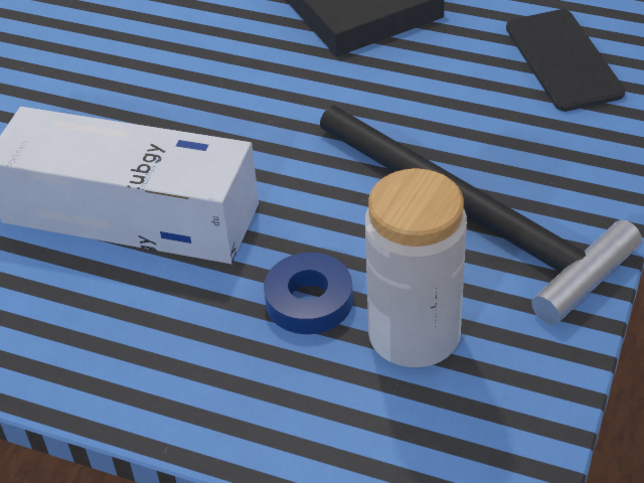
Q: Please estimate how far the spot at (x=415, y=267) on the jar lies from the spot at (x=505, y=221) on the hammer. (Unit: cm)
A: ~18.3 centimeters
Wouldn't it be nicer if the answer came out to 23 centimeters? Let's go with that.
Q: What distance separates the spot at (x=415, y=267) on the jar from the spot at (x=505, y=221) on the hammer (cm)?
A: ~18.3 centimeters
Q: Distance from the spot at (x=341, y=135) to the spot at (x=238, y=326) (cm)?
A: ~22.2 centimeters
